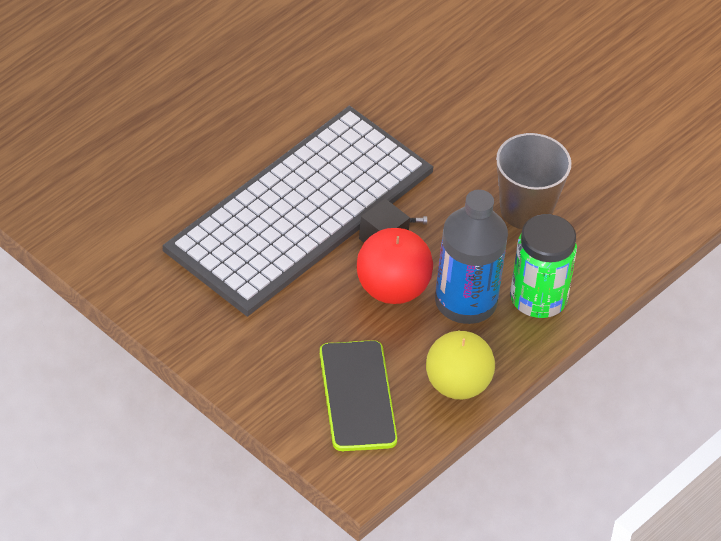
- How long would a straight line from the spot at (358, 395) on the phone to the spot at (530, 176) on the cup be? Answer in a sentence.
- They're about 0.36 meters apart.
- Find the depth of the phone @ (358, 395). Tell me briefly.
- Somewhere near 3.42 meters.
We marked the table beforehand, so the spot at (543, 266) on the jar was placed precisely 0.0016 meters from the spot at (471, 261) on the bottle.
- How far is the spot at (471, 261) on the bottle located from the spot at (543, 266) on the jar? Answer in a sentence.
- About 0.08 meters, going by the photo. Is 0.0016 meters a typo?
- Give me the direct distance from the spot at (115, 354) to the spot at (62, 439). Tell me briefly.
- 0.15 meters or so.
